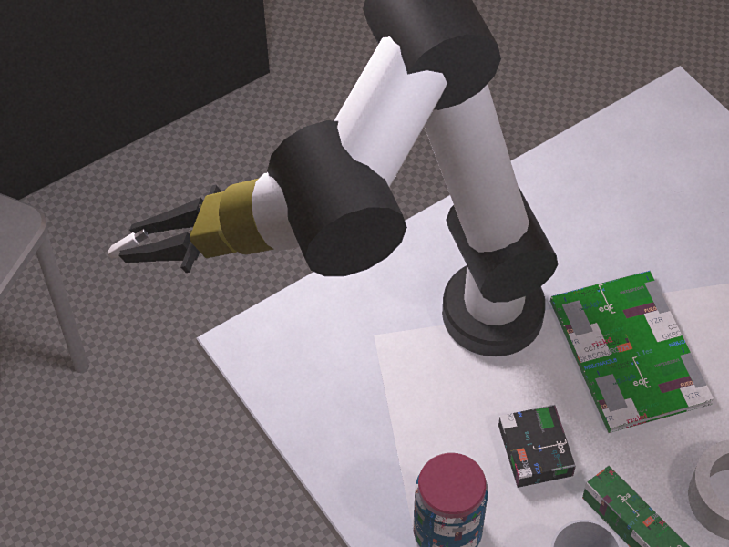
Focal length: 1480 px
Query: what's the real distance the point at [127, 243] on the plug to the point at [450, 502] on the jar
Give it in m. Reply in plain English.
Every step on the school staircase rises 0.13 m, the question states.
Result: Somewhere around 0.46 m.
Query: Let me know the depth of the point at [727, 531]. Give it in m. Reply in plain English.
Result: Close to 1.73 m.
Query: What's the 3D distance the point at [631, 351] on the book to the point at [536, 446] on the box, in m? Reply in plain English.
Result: Around 0.19 m.
